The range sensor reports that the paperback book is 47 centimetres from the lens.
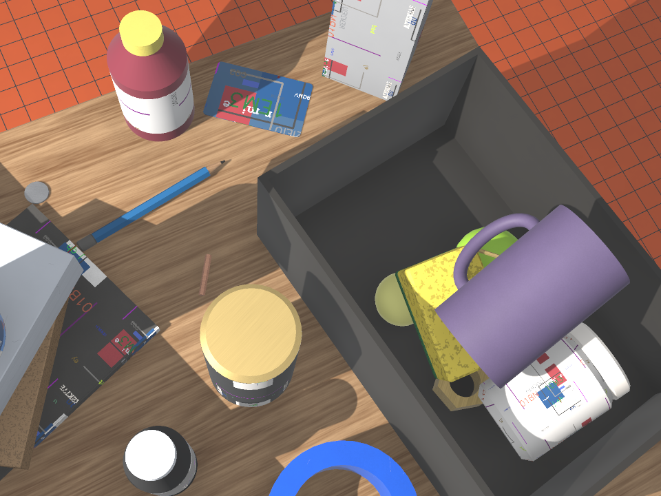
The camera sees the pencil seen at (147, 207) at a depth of 67.4 centimetres.
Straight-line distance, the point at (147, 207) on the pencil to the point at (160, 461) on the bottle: 23.6 centimetres.
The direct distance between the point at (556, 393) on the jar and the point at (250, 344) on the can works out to 21.8 centimetres.
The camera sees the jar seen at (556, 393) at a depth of 57.4 centimetres.
